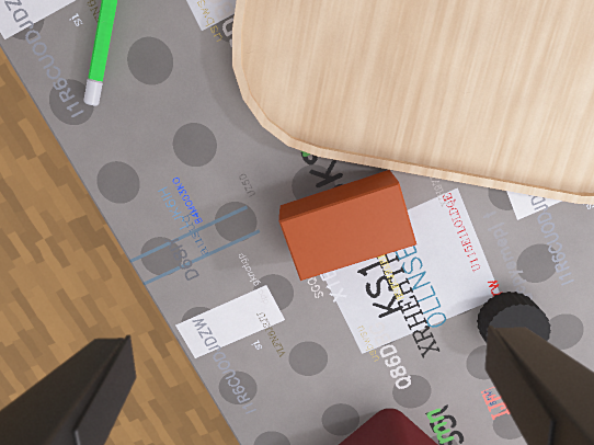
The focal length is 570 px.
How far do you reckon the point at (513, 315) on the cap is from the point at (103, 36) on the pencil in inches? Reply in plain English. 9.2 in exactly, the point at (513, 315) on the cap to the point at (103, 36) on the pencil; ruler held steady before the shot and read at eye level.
As the crow flies, the point at (513, 315) on the cap to the point at (103, 36) on the pencil is 9.2 in.

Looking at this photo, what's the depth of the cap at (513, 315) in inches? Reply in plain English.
The cap at (513, 315) sits 11.2 in from the camera.

